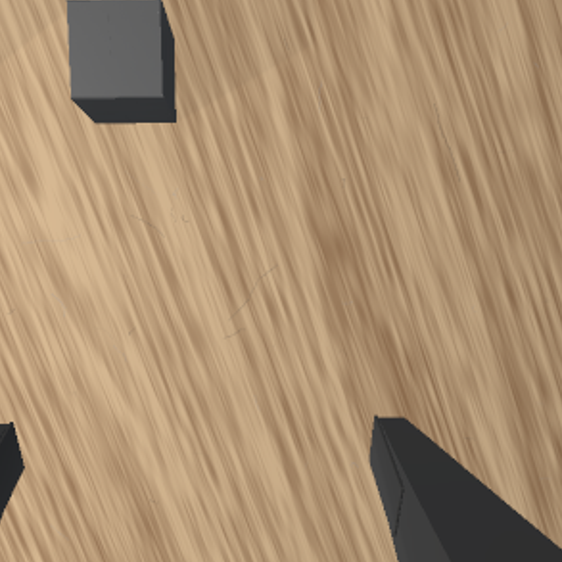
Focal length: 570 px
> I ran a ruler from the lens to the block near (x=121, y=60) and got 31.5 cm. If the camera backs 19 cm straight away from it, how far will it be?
50.5 cm
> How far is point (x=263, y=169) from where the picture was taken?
36.8 cm
